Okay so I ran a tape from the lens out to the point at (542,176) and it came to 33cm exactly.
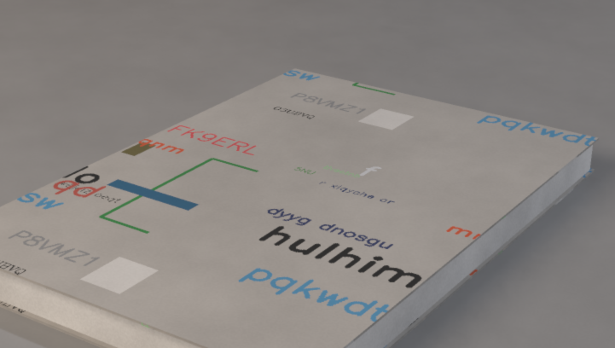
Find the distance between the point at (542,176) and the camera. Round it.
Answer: 33cm
